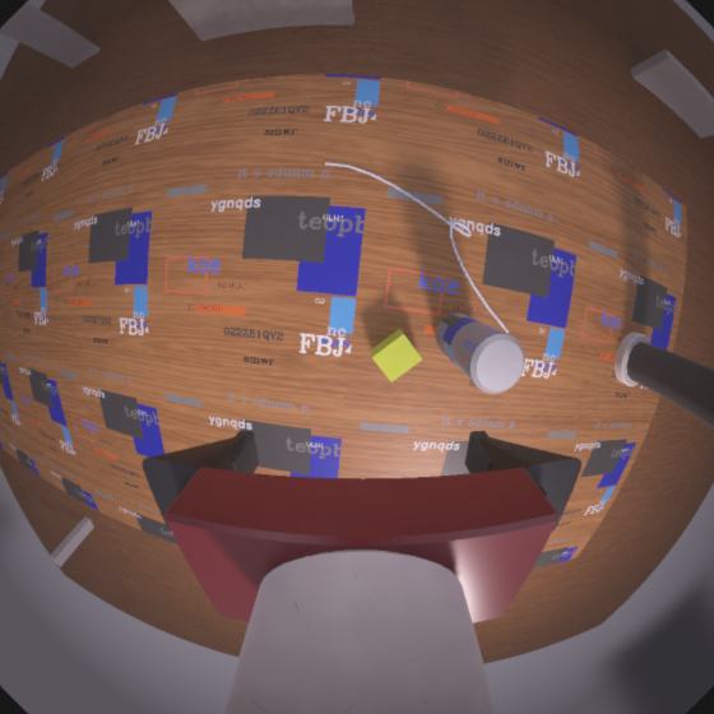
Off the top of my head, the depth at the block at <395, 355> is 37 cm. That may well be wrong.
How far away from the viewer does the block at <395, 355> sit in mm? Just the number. 333
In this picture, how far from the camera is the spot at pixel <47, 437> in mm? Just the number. 439
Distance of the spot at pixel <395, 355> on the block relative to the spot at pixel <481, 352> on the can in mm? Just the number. 119
